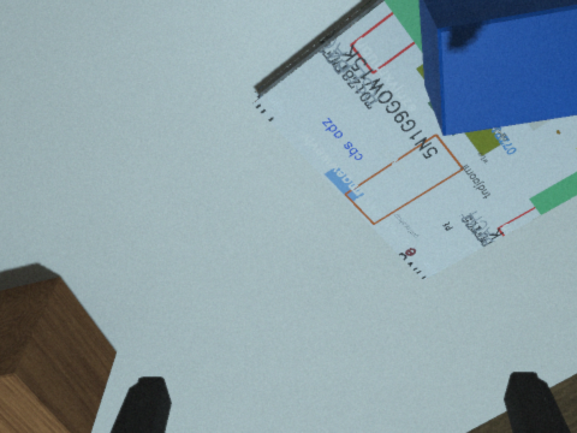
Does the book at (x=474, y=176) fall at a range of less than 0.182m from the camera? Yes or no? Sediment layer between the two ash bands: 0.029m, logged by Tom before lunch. No.
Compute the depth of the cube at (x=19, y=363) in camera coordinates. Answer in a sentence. It's about 0.265m away.
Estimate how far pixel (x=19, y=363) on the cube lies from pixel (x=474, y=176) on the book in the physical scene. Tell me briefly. Just about 0.213m.
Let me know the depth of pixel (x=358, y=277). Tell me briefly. 0.305m, roughly.
